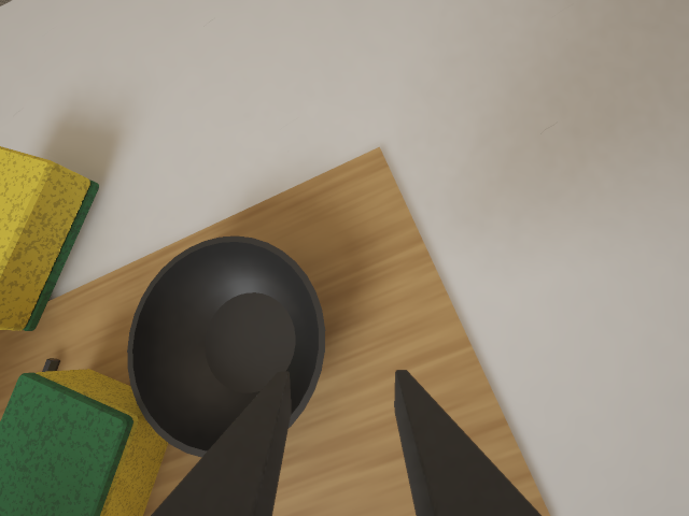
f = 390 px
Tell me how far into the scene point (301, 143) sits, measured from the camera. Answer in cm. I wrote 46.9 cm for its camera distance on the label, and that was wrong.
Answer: 23.1
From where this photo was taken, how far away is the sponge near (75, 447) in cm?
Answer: 17.4
